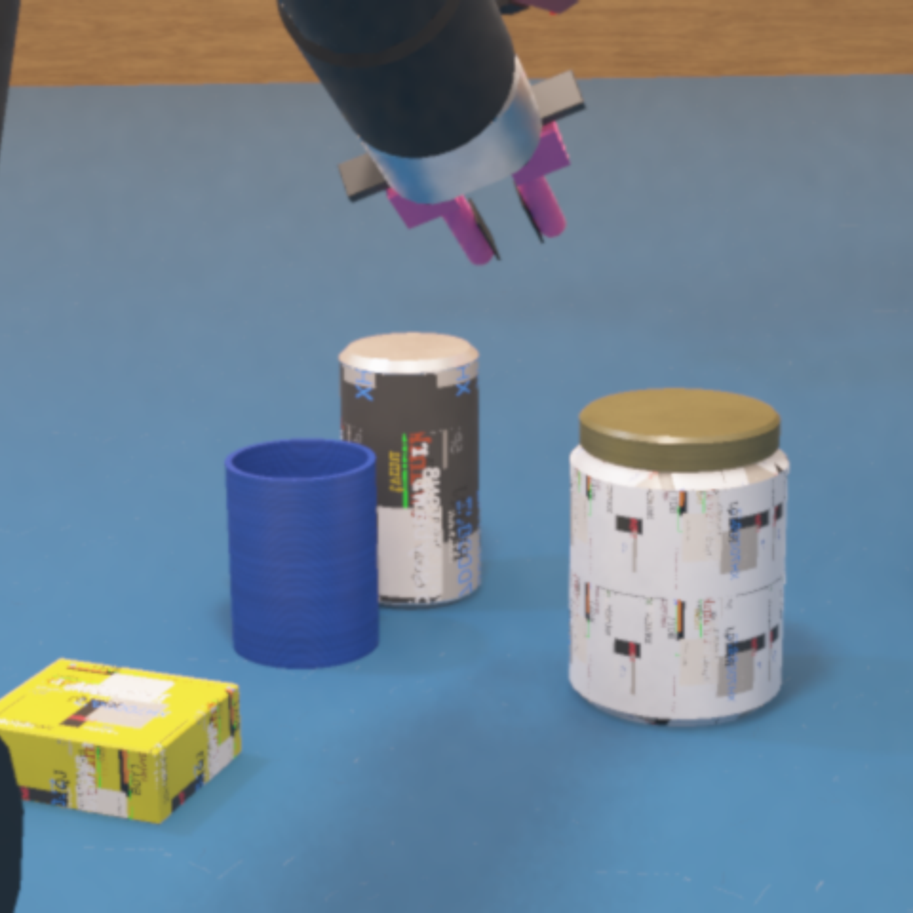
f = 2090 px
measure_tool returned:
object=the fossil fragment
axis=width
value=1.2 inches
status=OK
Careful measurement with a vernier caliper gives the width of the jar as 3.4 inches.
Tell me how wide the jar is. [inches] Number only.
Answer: 3.4
